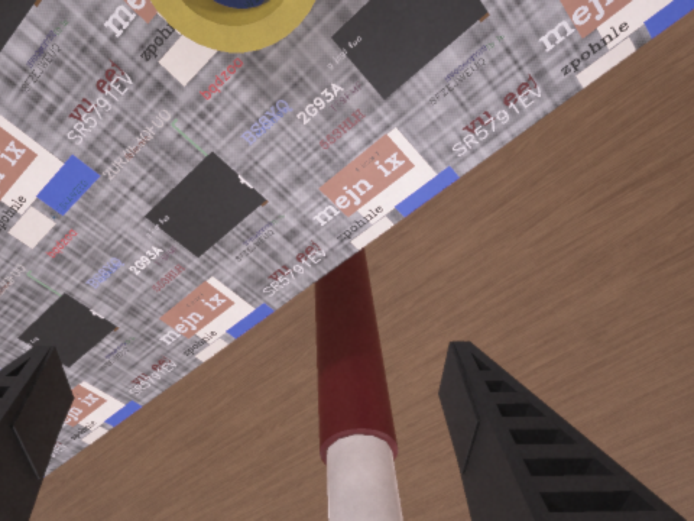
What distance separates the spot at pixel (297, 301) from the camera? approximately 148.8 cm
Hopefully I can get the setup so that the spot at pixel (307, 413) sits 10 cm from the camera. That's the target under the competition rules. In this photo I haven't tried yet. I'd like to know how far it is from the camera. approximately 178.3 cm
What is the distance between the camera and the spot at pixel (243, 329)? approximately 50.9 cm
